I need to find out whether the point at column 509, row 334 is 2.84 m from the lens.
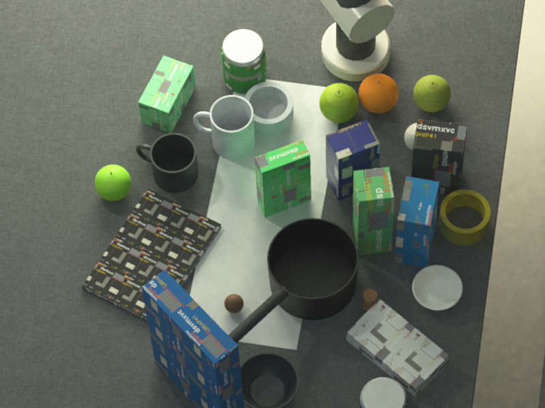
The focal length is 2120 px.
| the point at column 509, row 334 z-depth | 4.72 m |
